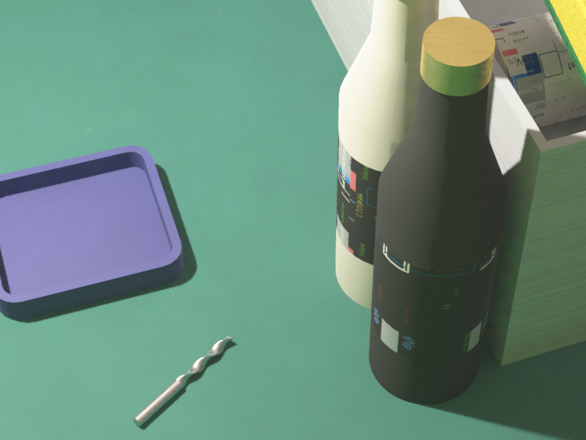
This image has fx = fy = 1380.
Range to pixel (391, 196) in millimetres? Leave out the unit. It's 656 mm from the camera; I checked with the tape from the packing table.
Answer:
656
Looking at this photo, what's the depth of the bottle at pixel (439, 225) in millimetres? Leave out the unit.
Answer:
646
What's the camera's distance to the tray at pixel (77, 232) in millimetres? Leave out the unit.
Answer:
838
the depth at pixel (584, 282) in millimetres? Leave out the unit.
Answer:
739
